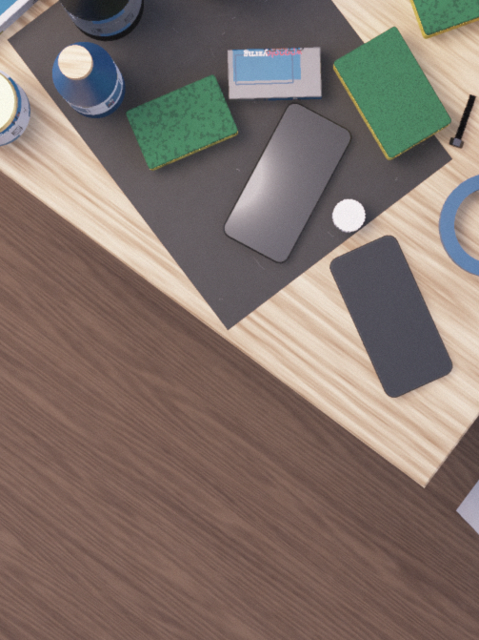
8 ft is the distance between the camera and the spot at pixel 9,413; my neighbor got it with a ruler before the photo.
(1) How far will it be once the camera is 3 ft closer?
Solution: 5 ft
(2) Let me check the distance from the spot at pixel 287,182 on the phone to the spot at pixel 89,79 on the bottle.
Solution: 0.8 ft
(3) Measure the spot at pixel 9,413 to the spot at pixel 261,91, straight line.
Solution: 2.2 ft
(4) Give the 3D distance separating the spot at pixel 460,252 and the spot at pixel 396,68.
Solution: 0.5 ft
